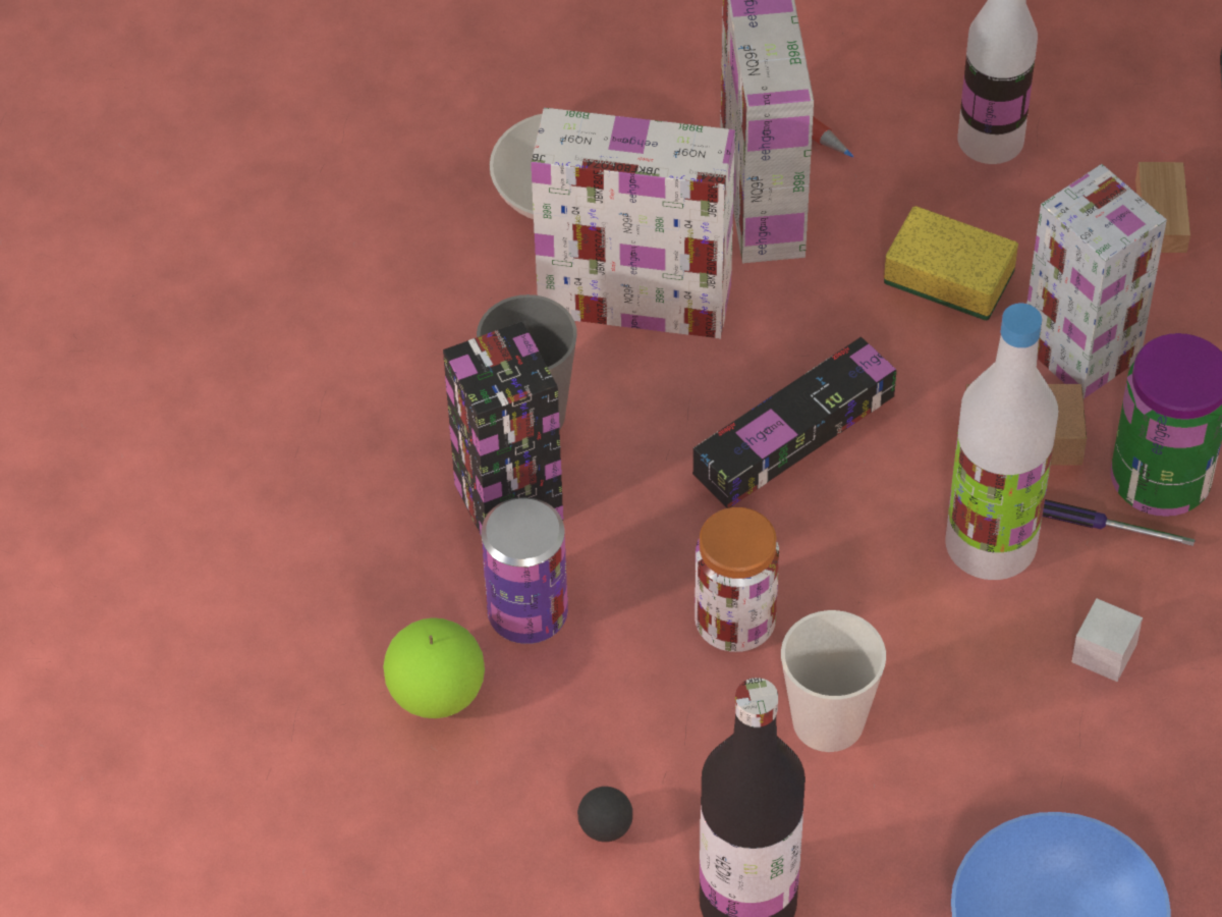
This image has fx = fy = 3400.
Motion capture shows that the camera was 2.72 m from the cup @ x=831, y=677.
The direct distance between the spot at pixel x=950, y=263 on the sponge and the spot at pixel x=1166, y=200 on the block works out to 0.21 m.
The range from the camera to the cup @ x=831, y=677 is 2.72 m.
